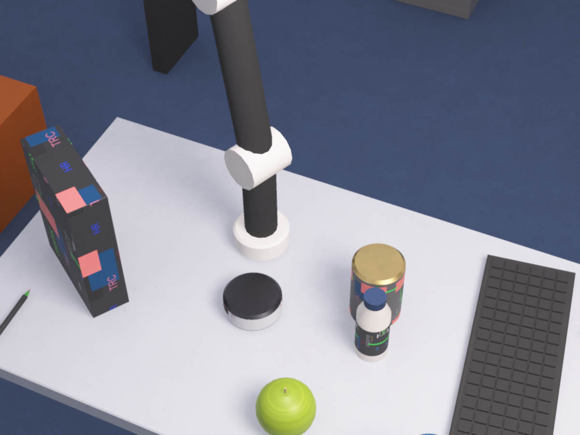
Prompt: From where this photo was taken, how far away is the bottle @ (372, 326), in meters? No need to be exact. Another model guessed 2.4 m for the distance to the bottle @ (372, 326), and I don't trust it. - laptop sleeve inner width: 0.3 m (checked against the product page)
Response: about 1.4 m

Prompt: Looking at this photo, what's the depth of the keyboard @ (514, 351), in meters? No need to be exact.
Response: about 1.4 m

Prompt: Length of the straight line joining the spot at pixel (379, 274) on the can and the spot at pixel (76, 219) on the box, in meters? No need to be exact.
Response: about 0.4 m

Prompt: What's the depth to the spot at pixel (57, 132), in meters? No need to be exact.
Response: about 1.4 m

